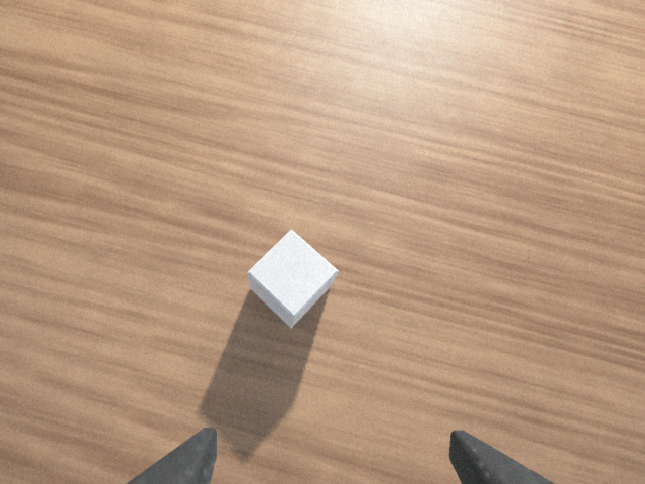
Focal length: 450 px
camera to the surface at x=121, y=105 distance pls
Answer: 33.4 cm
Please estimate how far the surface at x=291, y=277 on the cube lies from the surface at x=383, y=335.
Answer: 7.8 cm
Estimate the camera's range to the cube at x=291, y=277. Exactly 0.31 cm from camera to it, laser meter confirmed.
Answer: Roughly 26.3 cm. The 0.31 cm figure must have the wrong number or unit.
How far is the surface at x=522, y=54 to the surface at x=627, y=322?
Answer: 22.8 cm
